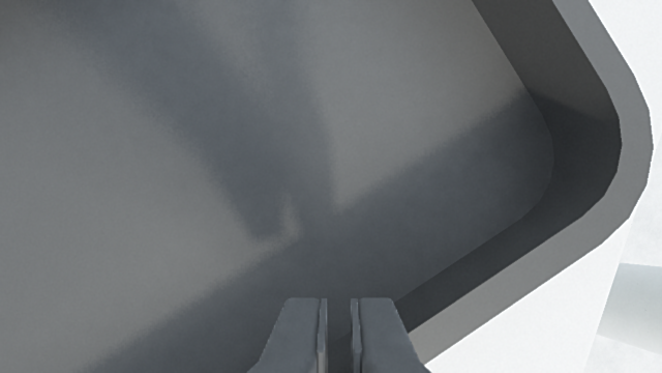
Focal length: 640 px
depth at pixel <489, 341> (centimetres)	17.5
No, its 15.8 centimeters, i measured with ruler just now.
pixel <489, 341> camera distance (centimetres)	15.8
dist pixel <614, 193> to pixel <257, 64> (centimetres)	8.4
